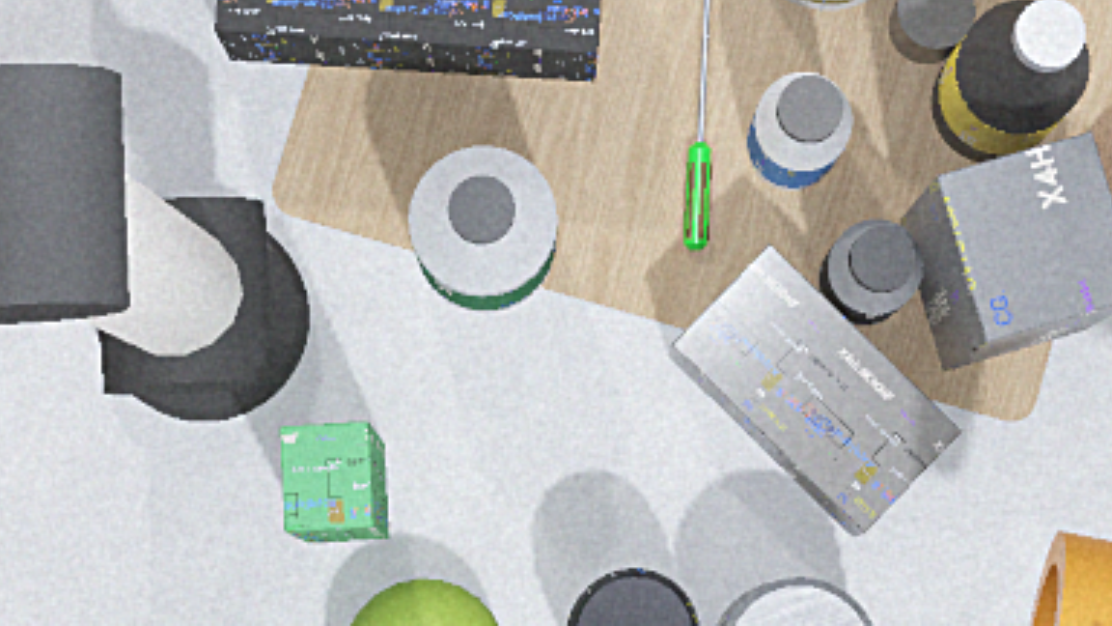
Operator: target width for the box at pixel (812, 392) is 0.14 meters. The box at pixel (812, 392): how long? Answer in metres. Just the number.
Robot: 0.12
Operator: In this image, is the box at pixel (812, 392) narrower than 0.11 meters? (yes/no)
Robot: yes
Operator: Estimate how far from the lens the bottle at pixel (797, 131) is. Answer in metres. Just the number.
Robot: 1.8
